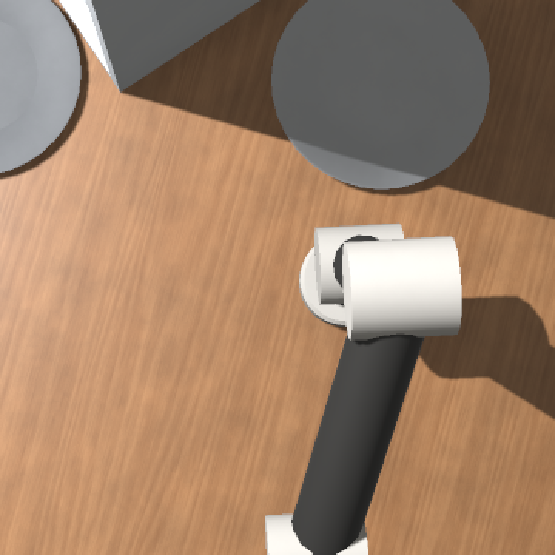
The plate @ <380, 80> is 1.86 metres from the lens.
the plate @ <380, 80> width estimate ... 0.26 metres
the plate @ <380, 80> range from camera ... 1.86 metres
